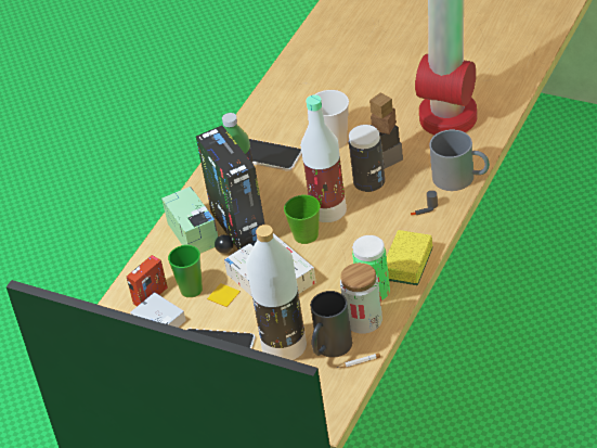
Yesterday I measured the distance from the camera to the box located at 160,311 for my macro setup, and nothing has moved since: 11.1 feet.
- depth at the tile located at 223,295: 11.3 feet
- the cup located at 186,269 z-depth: 11.1 feet
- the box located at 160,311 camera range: 11.1 feet
